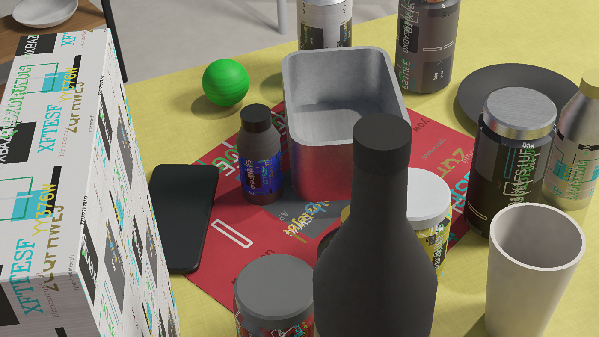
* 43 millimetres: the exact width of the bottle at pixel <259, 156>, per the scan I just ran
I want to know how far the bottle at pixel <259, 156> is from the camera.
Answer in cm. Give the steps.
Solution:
Actual span ~ 4.3 cm (from the question)
Opposite edges: (238, 156), (281, 152)
Span in pixels = sqrt((281 - 238)**2 + (156 - 152)**2) = 43 px
Focal length ~ 730 px
Distance from the camera = focal length * actual span / span in pixels = 730 * 4.3 / 43 = 73.0 cm
